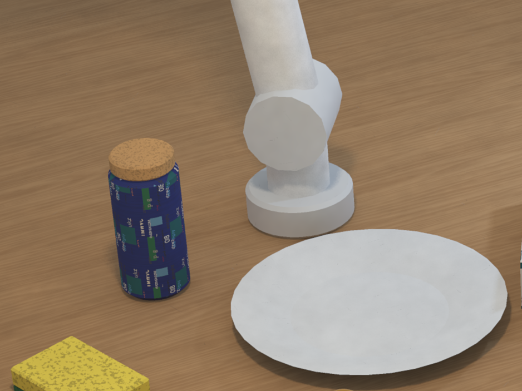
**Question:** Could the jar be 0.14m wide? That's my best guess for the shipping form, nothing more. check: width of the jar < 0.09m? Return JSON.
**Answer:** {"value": true}

